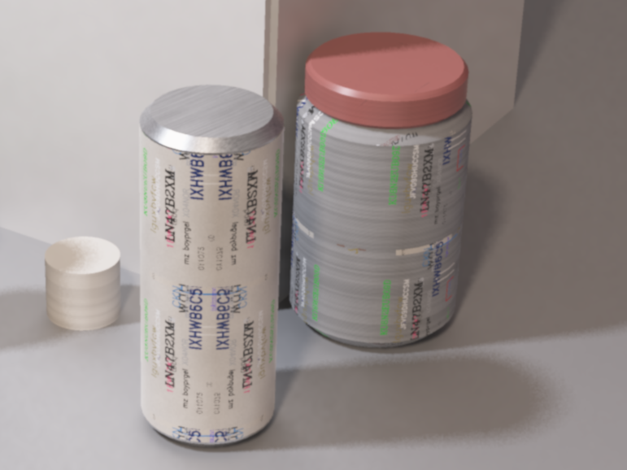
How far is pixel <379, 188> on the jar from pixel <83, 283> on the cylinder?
Close to 13.4 cm.
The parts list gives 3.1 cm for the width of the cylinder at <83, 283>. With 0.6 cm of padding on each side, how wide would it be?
It works out to 4.3 cm.
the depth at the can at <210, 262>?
71 cm from the camera.
